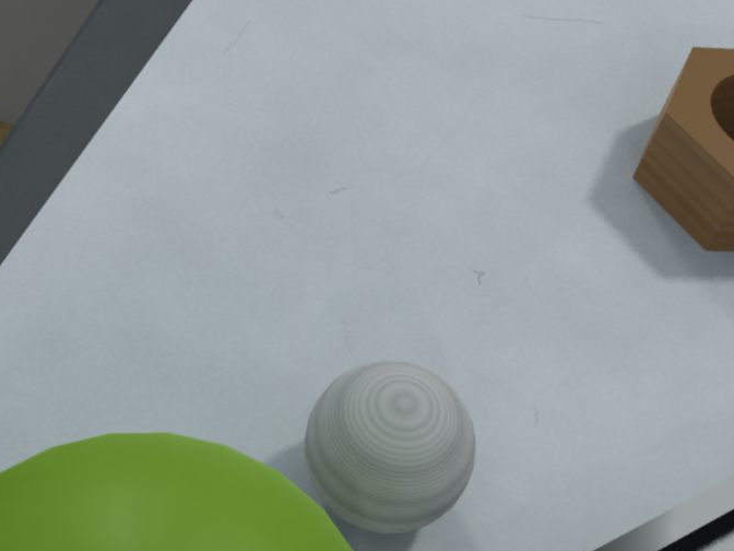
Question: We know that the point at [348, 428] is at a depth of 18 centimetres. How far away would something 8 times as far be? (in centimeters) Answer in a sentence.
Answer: Going by the figure you gave, it's 144 cm.

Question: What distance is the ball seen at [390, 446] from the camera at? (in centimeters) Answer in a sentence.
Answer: The z-distance from the camera to the ball seen at [390, 446] is 17.8 cm.

